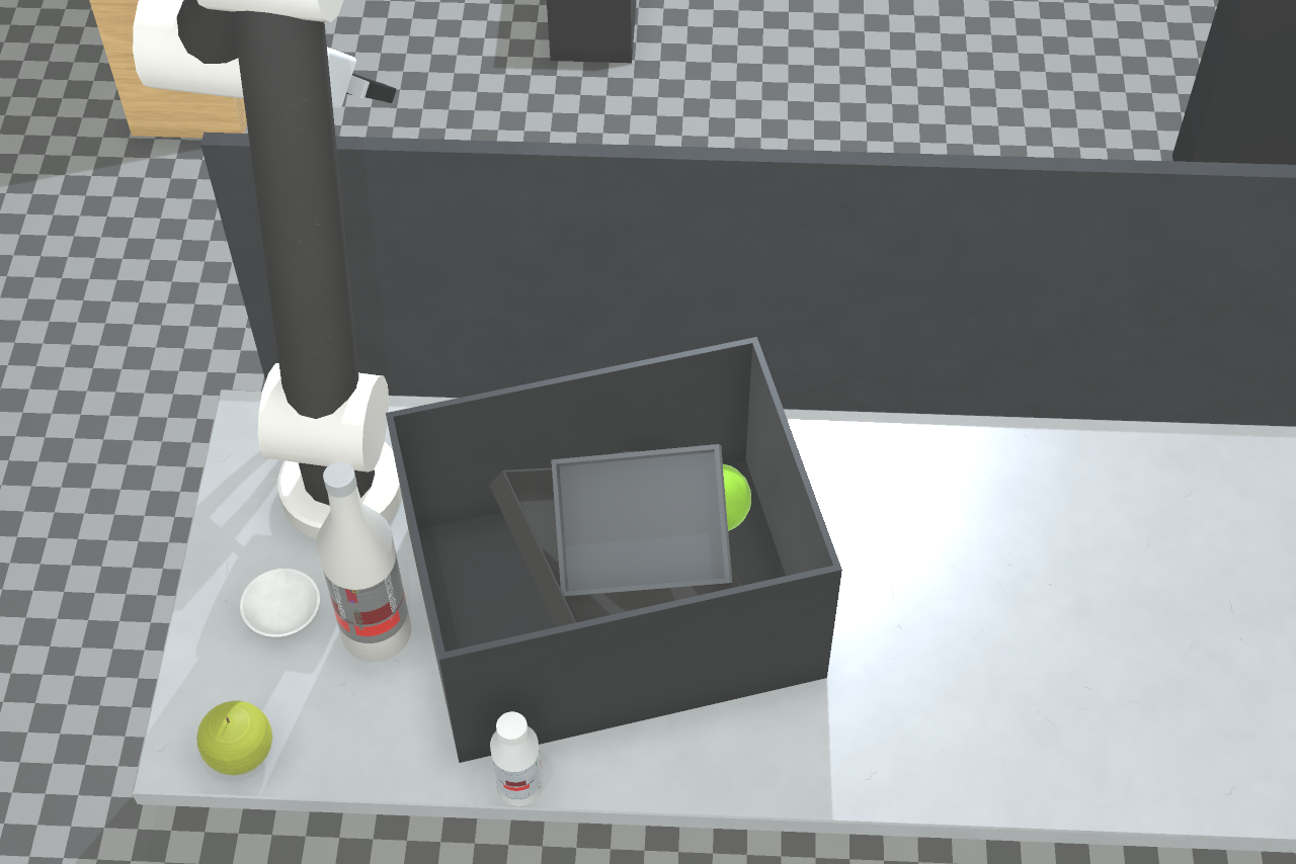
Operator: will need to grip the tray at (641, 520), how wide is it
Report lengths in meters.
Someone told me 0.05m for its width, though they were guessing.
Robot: 0.17
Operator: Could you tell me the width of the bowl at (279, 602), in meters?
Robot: 0.09
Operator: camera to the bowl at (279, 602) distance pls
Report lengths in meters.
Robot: 2.14
